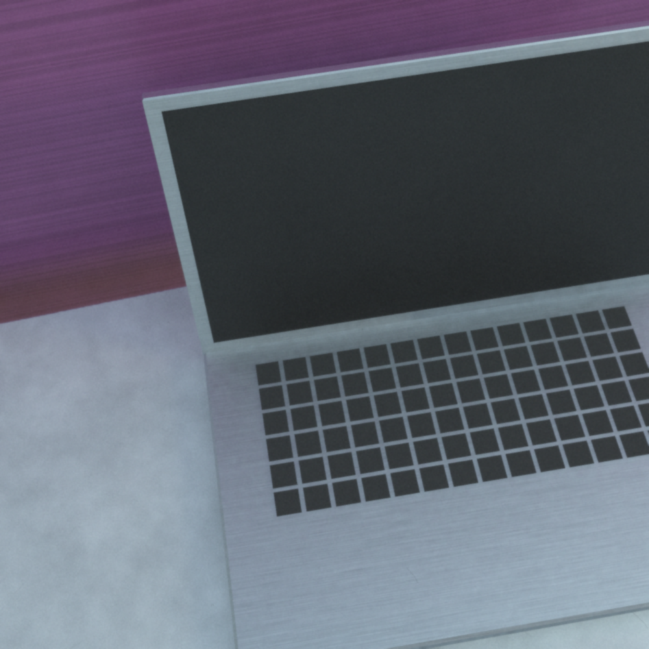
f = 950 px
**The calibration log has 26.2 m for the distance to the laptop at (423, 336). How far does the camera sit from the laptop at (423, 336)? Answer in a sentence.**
About 26.2 inches, going by the photo. Is 26.2 m a typo?

